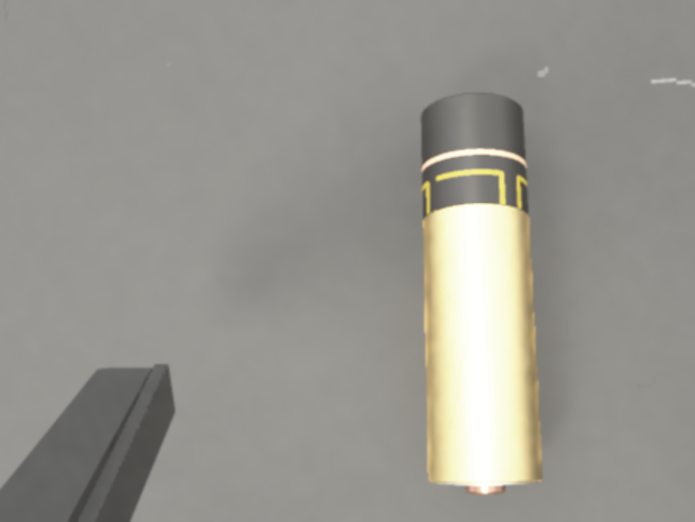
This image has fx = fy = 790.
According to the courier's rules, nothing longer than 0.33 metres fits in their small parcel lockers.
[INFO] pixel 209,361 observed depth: 0.118 metres
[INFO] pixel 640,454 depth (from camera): 0.102 metres
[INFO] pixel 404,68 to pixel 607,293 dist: 0.046 metres
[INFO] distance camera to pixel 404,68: 0.122 metres
